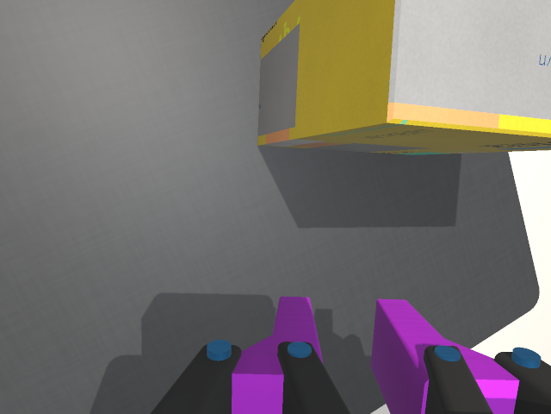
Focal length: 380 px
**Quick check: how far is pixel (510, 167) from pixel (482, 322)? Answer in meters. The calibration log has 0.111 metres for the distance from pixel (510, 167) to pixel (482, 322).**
0.111 metres

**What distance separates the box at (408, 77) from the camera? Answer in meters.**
around 0.093 metres

